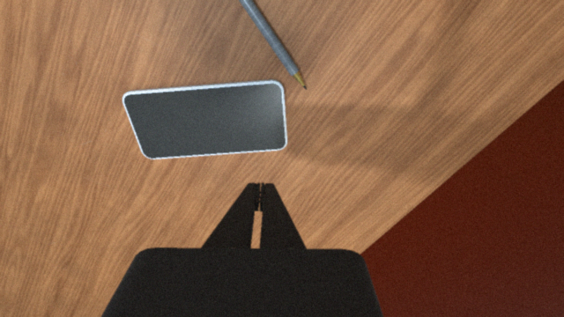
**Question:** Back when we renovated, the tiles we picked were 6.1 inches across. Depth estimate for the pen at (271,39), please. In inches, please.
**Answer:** It's about 9.8 inches away.

